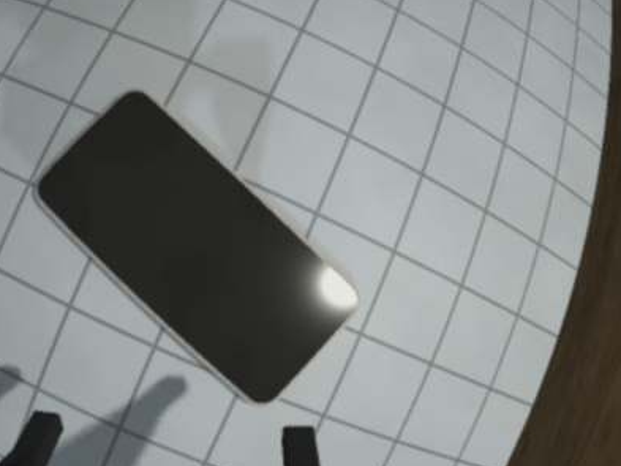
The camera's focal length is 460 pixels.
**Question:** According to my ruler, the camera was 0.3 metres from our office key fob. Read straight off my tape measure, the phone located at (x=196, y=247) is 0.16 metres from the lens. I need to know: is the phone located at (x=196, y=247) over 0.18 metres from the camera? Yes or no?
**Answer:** No

